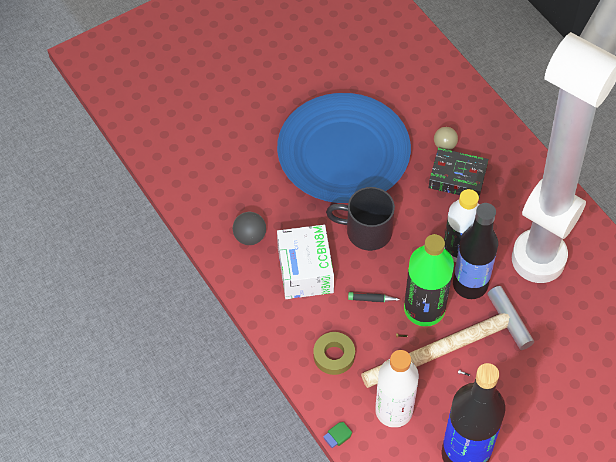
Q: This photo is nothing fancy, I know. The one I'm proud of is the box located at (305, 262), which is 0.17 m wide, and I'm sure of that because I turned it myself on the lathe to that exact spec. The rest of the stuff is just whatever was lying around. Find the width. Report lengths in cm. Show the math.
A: True span ≈ 17.0 cm (as stated)
There's nothing to calculate: the width is 17.0 cm.
